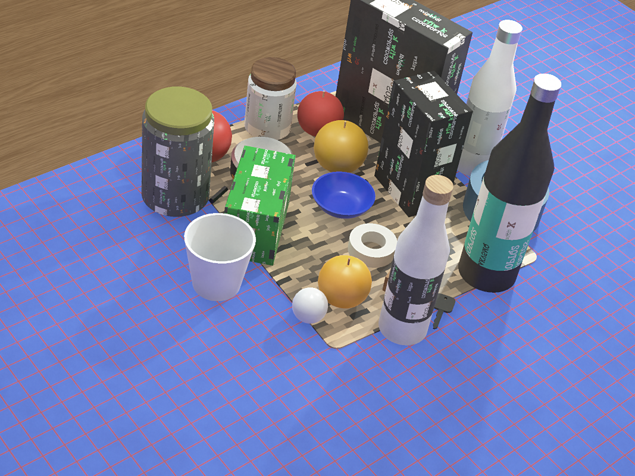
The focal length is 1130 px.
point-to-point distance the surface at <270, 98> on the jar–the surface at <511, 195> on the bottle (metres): 0.39
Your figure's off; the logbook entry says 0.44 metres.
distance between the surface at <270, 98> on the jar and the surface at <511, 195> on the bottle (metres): 0.44
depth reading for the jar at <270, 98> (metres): 1.74
